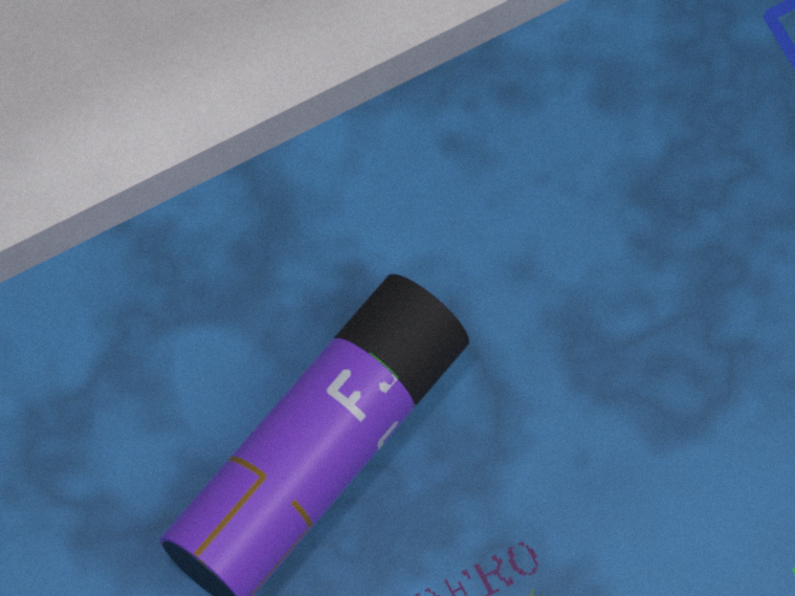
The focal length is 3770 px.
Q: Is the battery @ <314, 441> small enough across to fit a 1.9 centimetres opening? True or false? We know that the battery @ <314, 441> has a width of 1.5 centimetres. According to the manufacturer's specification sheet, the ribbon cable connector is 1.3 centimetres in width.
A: True
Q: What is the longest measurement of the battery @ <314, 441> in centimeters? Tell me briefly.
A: 5.2 centimetres end to end.
